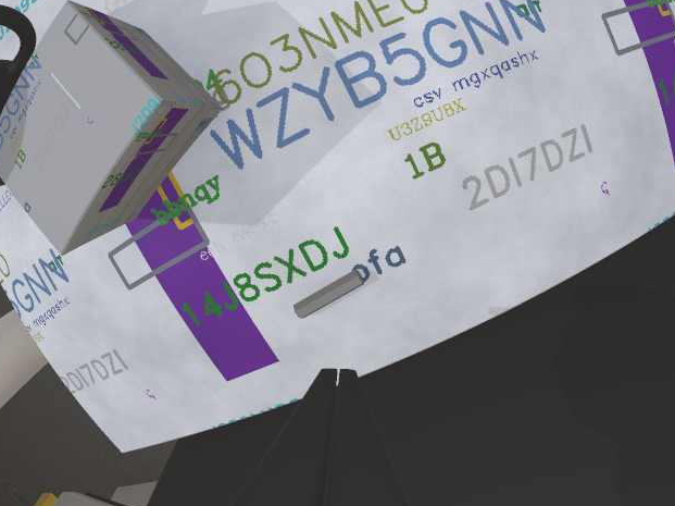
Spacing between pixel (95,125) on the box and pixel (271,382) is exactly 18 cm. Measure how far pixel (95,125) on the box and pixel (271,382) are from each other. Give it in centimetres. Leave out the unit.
18

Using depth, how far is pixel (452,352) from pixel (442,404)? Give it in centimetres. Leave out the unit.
5.7

